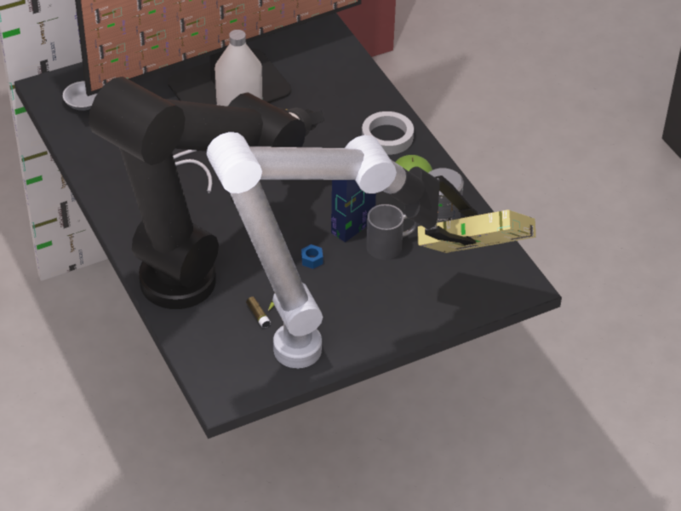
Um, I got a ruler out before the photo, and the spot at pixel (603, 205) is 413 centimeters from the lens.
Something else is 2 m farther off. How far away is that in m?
6.13
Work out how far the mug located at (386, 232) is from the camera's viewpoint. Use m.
3.1
